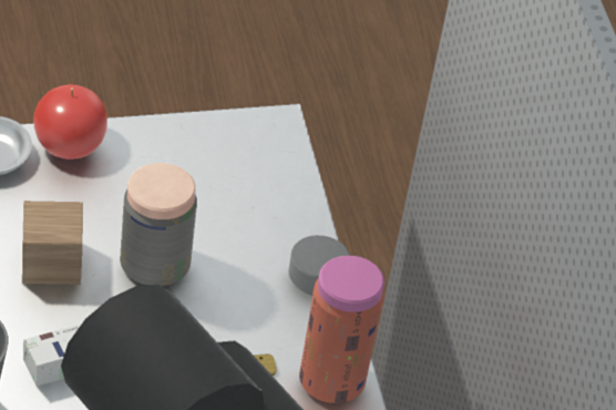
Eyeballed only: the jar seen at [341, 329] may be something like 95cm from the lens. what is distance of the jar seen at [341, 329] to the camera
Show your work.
Real size ≈ 6.1 cm
Endpoints: (308, 322), (374, 335)
Size in the image = √((374 − 308)² + (335 − 322)²) = 67 px
Focal length ≈ 2140 px
Distance from the camera = focal length × real size / size in the image = 2140 × 6.1 / 67 = 194.8 cm
